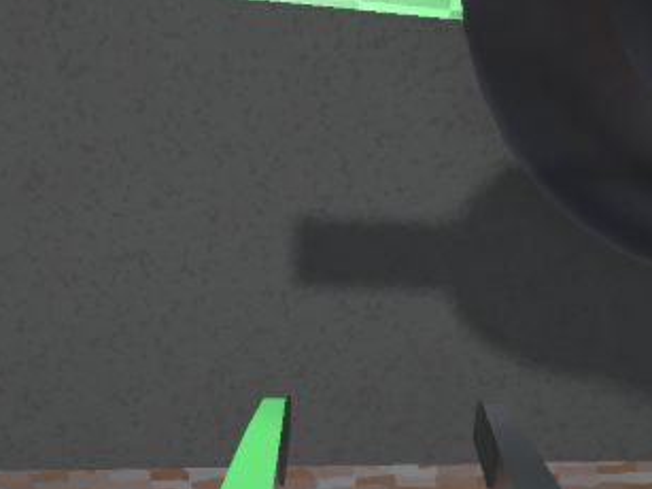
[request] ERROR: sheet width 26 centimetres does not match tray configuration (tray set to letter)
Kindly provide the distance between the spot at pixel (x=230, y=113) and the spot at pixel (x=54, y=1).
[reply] 6.4 centimetres
